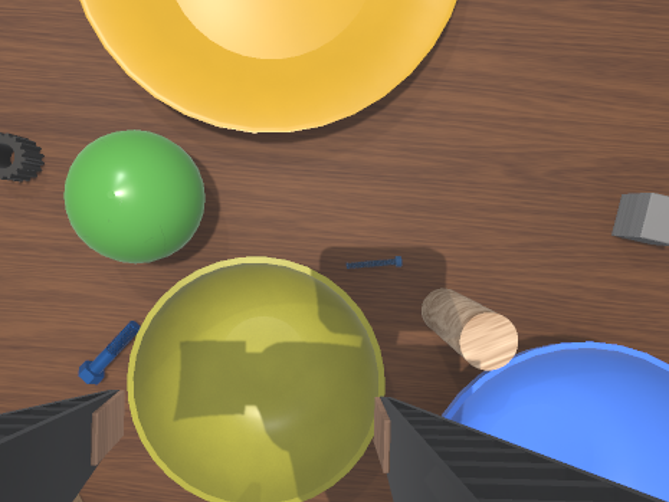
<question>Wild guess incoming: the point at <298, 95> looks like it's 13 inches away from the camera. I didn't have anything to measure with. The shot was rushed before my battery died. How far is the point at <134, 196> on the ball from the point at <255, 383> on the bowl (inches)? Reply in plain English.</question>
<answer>It's about 5.1 inches.</answer>
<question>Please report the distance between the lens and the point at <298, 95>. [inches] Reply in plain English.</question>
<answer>Depth: 9.9 inches.</answer>
